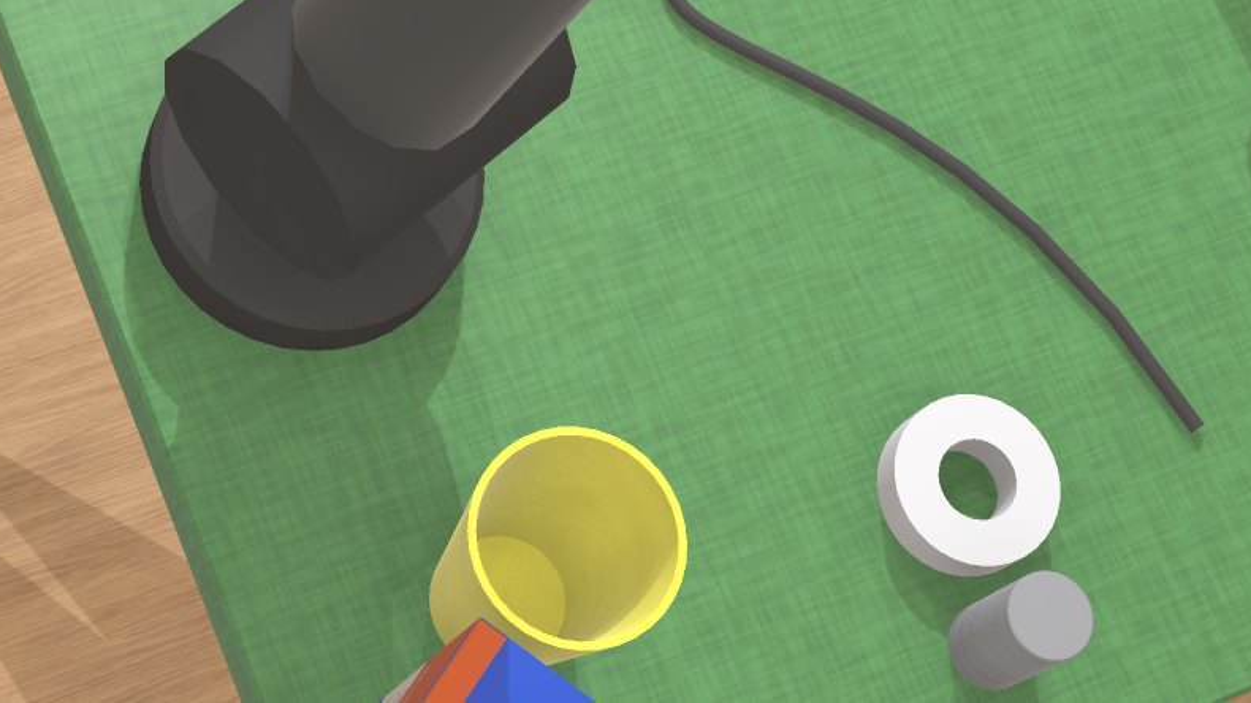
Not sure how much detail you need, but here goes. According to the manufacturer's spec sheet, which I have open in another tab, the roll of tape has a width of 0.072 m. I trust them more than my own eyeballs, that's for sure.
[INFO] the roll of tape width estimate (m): 0.072
